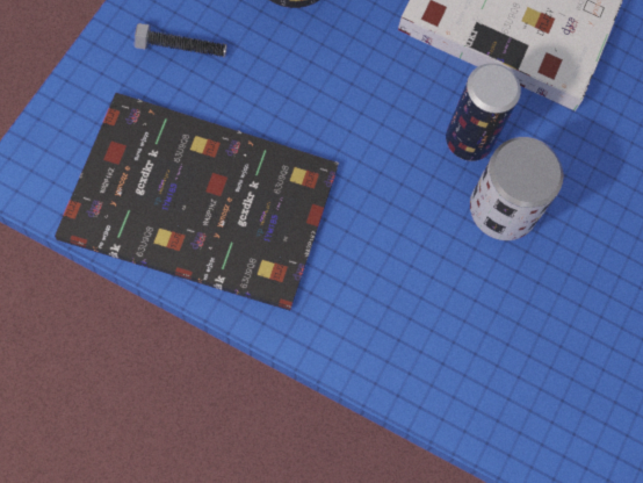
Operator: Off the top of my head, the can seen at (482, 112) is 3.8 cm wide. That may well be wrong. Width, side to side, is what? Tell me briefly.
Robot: About 5 cm across.
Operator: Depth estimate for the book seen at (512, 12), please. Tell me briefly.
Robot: Close to 129.7 cm.
